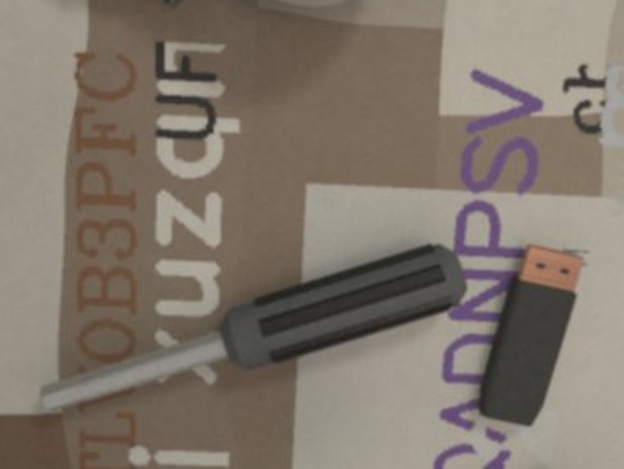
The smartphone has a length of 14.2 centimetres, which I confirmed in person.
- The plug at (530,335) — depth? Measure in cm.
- around 20.1 centimeters
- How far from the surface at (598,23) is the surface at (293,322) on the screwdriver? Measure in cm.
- around 10.2 centimeters
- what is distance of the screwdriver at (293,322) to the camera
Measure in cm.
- around 18.8 centimeters
